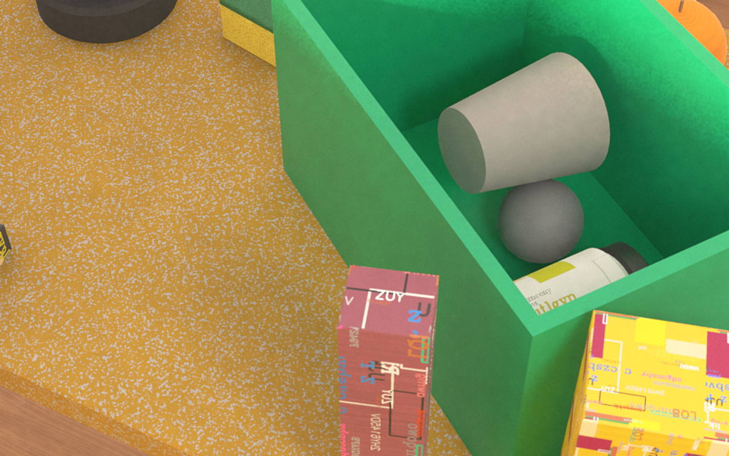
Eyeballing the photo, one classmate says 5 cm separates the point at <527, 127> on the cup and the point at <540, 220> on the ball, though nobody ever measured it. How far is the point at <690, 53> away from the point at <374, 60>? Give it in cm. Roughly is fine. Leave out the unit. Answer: 22
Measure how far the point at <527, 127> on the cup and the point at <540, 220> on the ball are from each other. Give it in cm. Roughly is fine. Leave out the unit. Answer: 6
